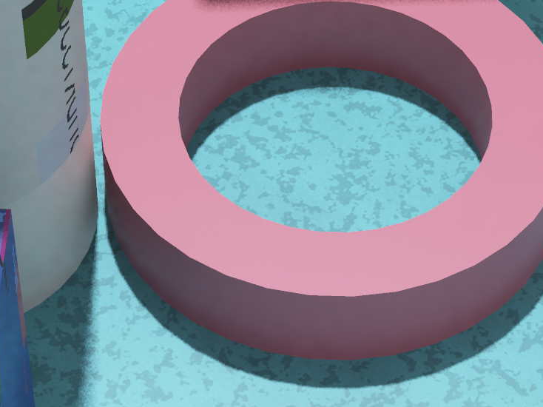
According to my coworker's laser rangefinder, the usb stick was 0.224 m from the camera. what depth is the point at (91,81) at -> Around 0.614 m.
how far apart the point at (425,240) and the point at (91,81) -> Close to 0.113 m.
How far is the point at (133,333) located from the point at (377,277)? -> Around 0.062 m.
